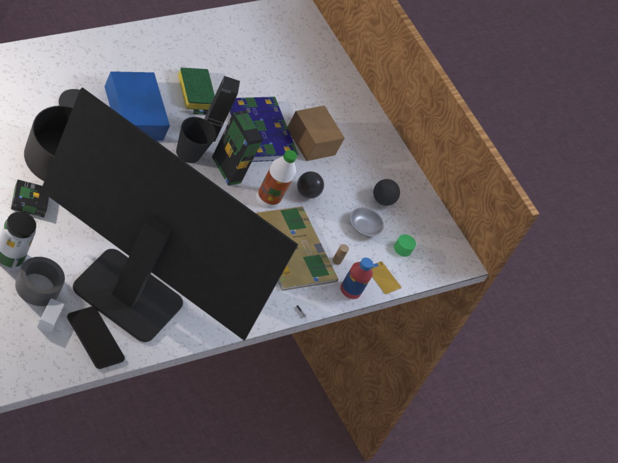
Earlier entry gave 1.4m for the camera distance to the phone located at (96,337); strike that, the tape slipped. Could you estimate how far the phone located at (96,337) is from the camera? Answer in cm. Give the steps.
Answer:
Real size ≈ 7.3 cm
Endpoints: (82, 345), (109, 329)
Apparent size = sqrt((109 - 82)^2 + (345 - 329)^2) = 31 px
Focal length ≈ 2080 px
Distance = focal length * real size / apparent size = 2080 * 7.3 / 31 = 489.8 cm
